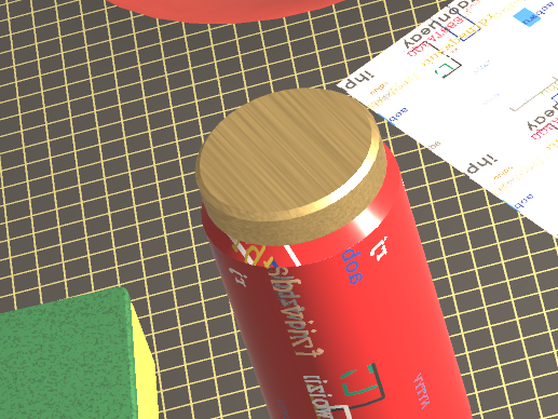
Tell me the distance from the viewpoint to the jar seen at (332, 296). 47.3 inches
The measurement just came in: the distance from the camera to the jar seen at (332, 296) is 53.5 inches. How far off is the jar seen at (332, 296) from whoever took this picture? 53.5 inches
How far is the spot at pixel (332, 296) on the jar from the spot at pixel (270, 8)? 11.9 inches
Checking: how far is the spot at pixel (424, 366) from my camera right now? 55.3 inches
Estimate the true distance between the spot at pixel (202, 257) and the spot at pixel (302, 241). 8.8 inches
